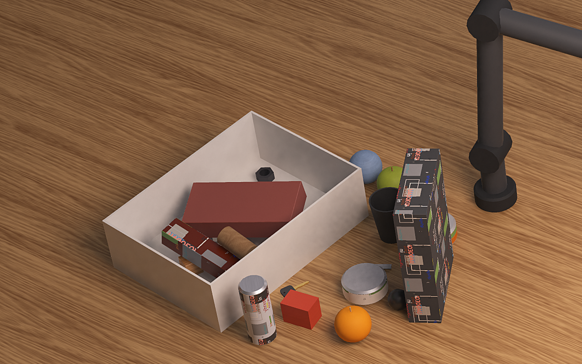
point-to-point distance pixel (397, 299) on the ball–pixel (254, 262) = 0.27 m
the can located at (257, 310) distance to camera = 4.39 m
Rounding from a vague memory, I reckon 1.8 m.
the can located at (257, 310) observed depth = 4.39 m
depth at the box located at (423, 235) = 4.29 m
